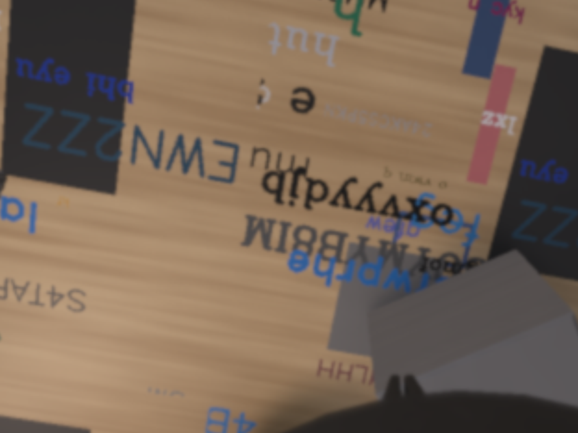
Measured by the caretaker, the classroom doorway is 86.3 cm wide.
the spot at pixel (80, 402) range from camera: 22.8 cm
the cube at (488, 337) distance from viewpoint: 15.7 cm
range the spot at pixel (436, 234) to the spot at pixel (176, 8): 10.8 cm
